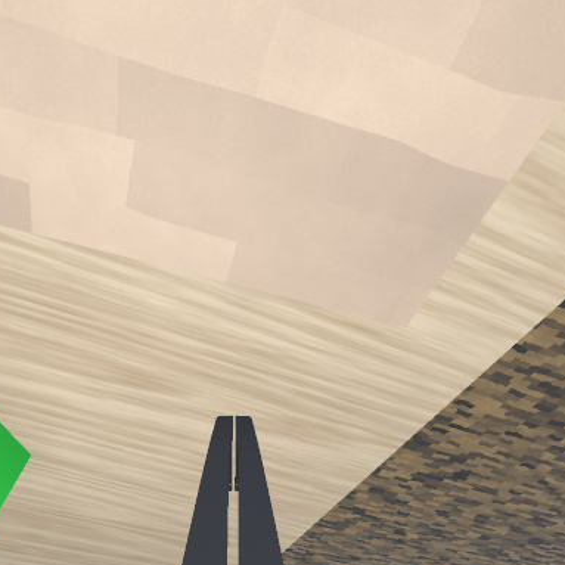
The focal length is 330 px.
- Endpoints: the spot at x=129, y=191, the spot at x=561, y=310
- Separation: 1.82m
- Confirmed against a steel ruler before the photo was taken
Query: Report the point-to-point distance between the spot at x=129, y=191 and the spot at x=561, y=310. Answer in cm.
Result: 182 cm
